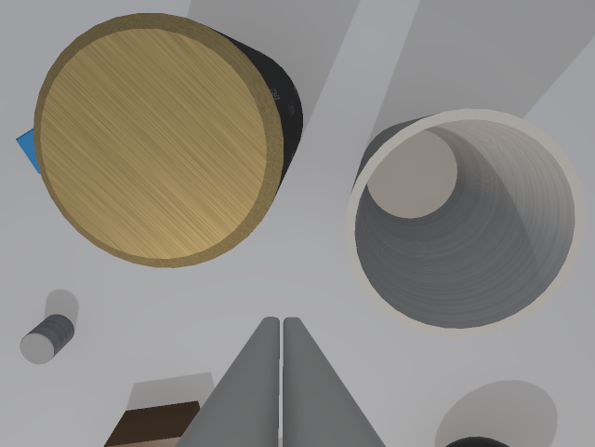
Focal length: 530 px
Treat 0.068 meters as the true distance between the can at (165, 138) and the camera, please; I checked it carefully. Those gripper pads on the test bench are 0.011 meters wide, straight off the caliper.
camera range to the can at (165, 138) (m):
0.068
